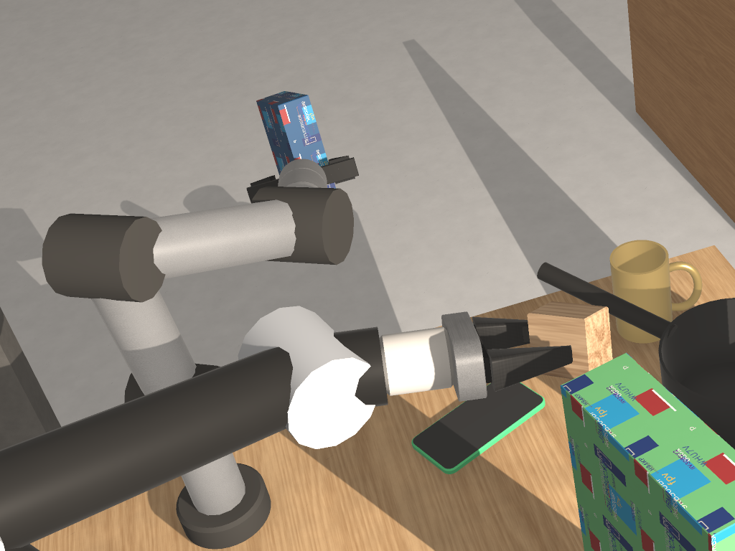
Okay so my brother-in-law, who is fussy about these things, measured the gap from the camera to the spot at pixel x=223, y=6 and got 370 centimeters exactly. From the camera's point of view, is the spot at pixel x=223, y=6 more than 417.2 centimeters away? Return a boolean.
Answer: False
